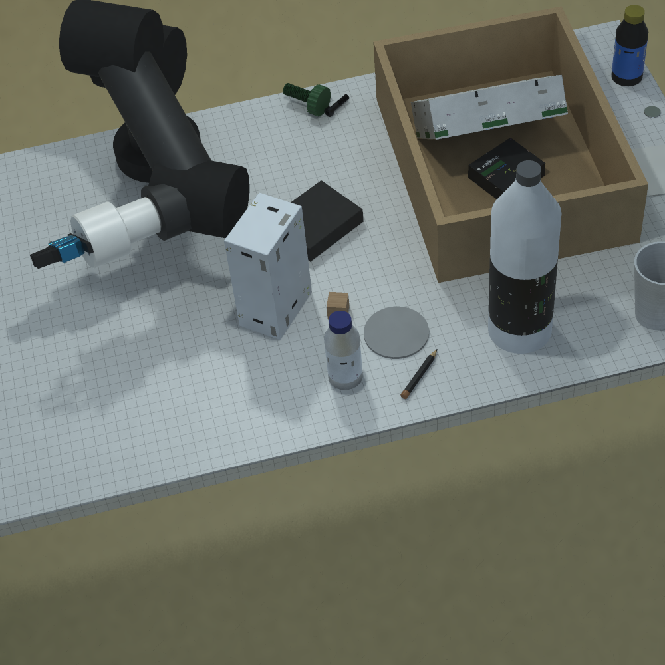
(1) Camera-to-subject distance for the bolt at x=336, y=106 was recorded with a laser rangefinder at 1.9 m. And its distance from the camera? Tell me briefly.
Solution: From what you told me, 1.9 m.
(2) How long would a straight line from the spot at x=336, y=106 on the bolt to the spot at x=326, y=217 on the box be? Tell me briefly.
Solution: 0.21 m
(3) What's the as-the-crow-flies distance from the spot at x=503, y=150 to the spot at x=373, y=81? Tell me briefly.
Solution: It comes to 0.24 m.
